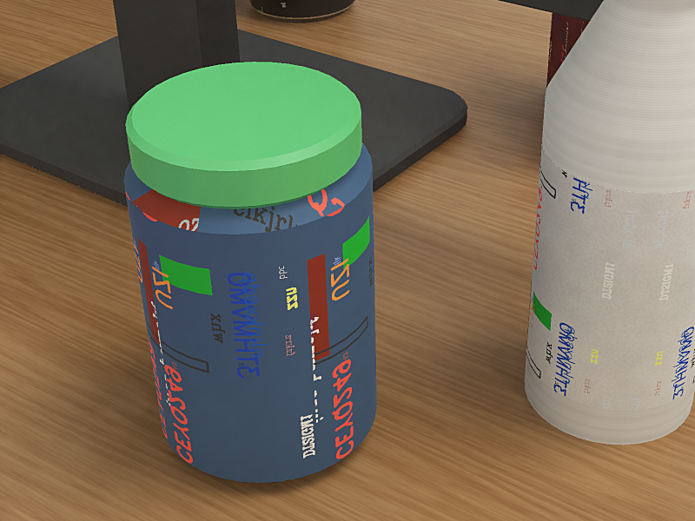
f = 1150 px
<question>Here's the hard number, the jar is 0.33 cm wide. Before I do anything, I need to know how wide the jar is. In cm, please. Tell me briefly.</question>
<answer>Roughly 7.1 cm. The 0.33 cm figure must have the wrong number or unit.</answer>
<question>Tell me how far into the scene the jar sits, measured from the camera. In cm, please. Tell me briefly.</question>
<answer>Approximately 32 cm.</answer>
